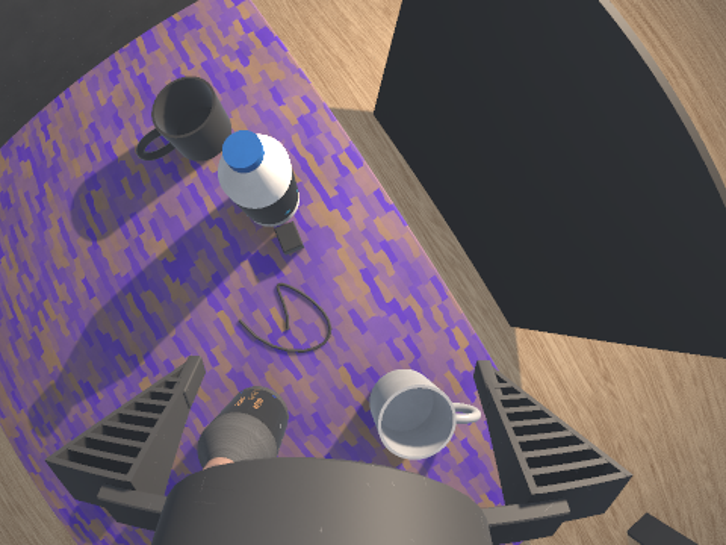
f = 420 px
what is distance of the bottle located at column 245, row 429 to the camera ~30.3 centimeters
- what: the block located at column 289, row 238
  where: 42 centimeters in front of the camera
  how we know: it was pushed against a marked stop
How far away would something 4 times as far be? 168 centimeters
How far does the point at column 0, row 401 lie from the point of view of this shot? ~40 centimeters
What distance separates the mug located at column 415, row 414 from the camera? ~44 centimeters
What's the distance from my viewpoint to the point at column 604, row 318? ~78.3 centimeters
